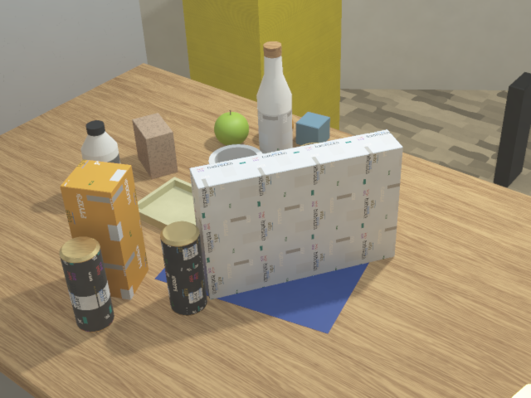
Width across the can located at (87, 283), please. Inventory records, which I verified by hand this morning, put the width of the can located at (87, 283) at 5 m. It looks closer to 5 centimeters, so I'd double-check that 5 m.
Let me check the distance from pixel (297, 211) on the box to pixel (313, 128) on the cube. 38 centimeters.
